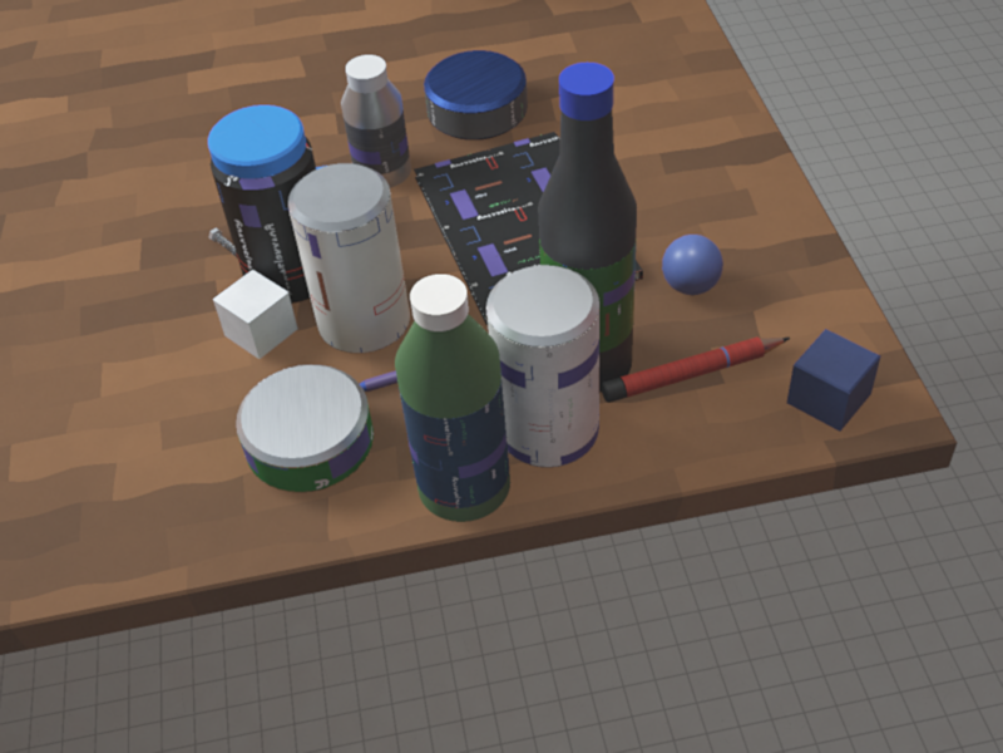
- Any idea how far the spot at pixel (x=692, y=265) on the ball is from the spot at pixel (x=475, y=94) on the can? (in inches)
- It's about 10.3in.
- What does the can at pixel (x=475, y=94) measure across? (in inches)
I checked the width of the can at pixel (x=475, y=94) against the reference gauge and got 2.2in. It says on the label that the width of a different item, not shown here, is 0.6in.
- 2.2in, going by the figure you gave.
